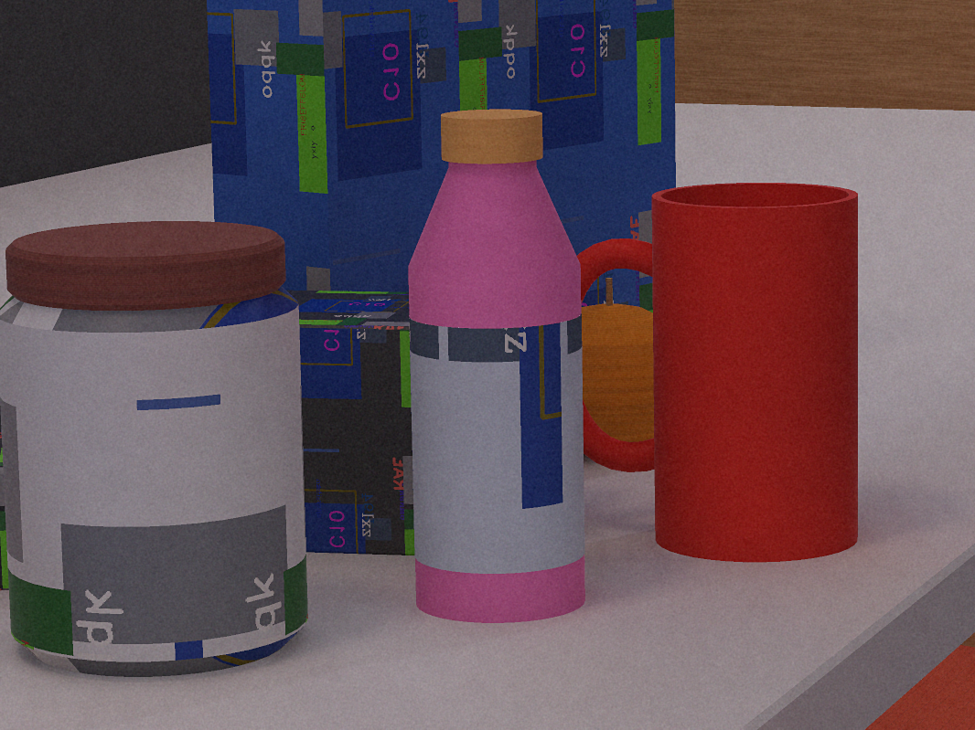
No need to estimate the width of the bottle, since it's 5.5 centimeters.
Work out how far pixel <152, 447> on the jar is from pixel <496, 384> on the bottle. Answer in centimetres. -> 12 centimeters
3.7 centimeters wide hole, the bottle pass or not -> no
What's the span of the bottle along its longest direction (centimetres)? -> 16.5 centimeters
